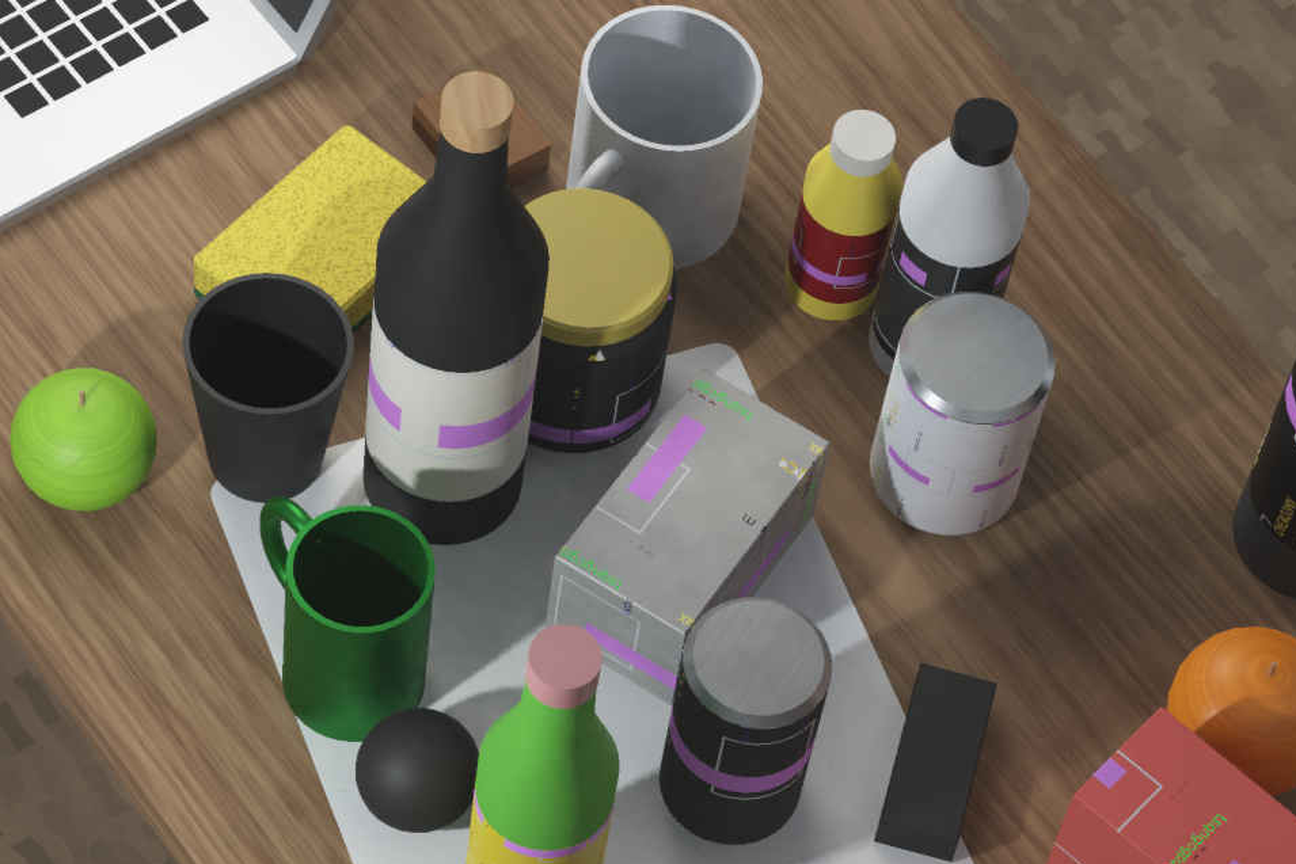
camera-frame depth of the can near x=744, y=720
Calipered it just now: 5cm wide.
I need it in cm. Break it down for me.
Real span = 5.0 cm (your figure)
Edge pixels: (673, 703), (815, 738)
Span in pixels = sqrt((815 - 673)^2 + (738 - 703)^2) = 146 px
Focal length: about 4170 px
Distance from the camera = focal length * real span / span in pixels = 4170 * 5.0 / 146 = 142.8 cm
